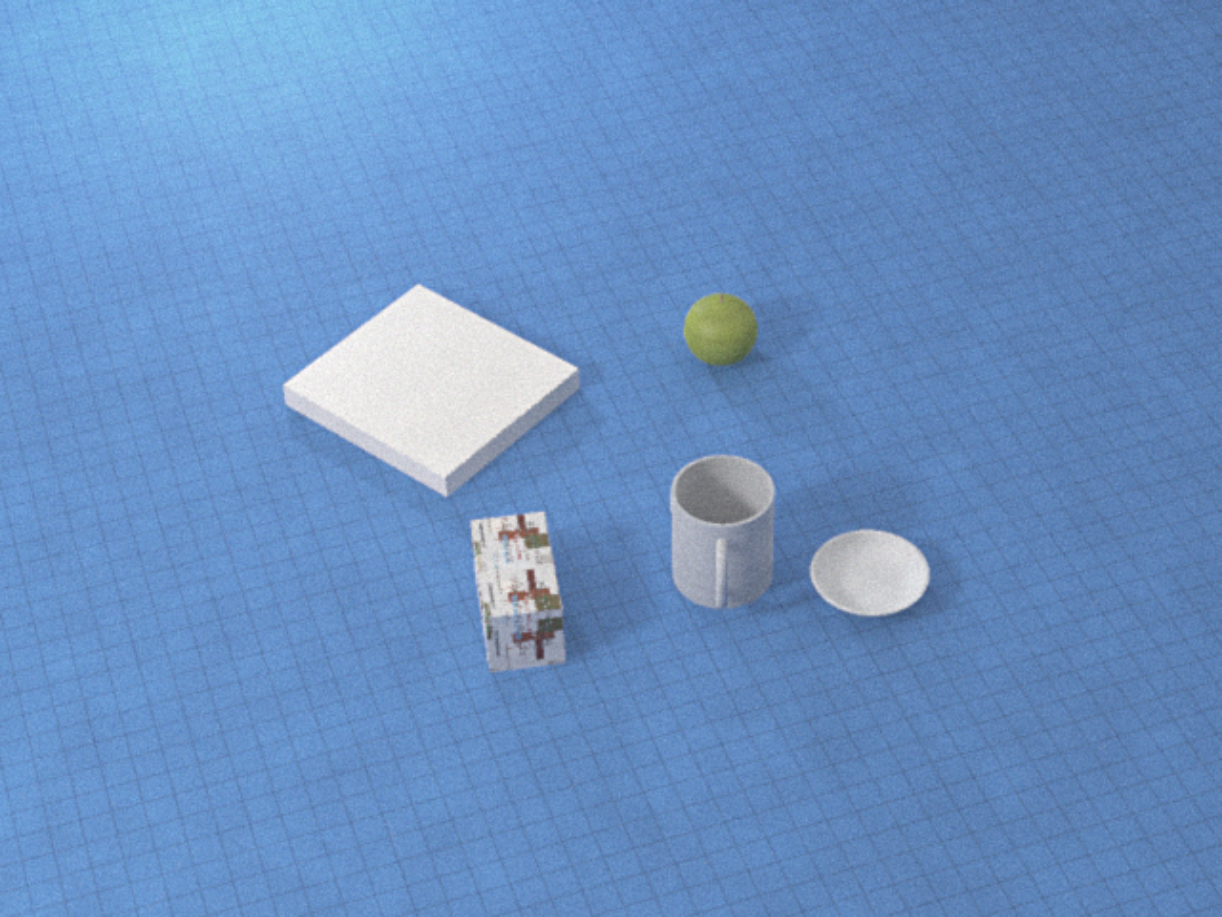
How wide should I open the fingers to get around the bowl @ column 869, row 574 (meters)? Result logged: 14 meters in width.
About 0.1 meters, going by the photo. Is 14 meters a typo?
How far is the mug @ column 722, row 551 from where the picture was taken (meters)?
2.2 meters
